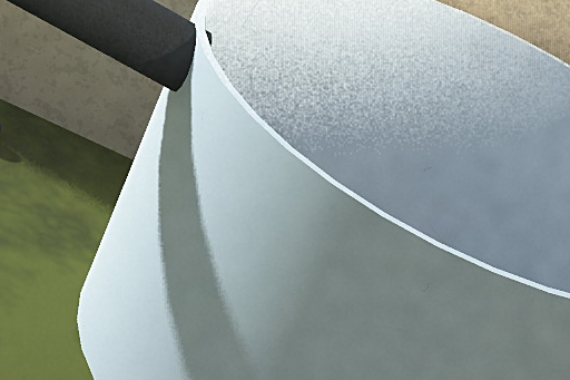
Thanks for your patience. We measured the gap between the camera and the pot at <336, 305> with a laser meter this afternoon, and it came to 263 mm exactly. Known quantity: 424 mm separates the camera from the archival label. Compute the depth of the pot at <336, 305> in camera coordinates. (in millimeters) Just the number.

263

